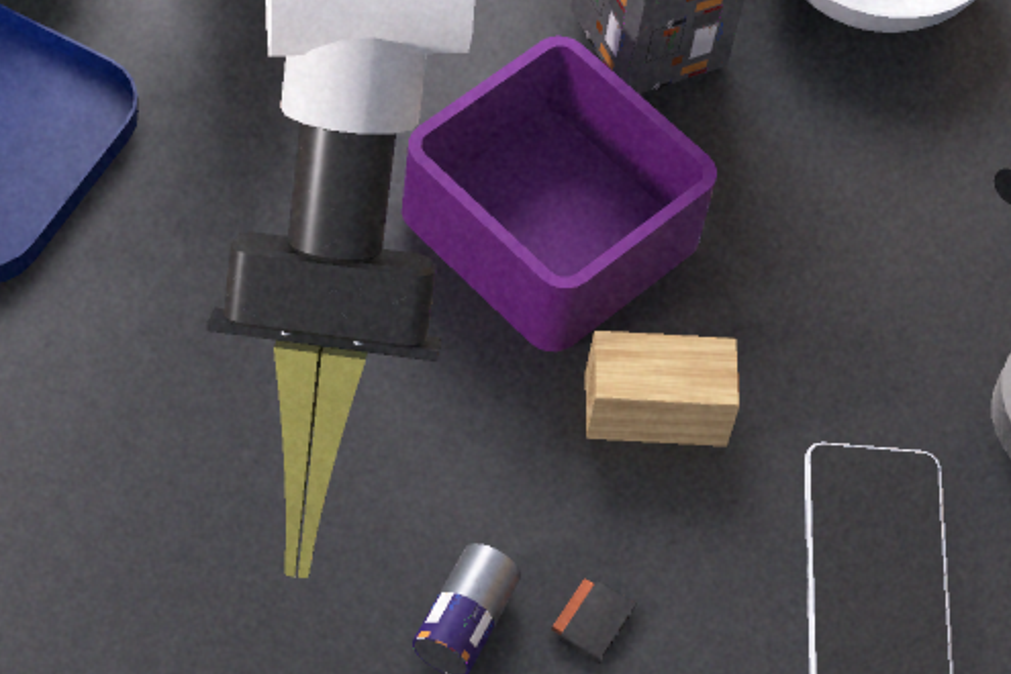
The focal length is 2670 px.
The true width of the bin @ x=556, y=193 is 15 cm.
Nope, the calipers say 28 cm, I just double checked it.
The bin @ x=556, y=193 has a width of 28 cm.
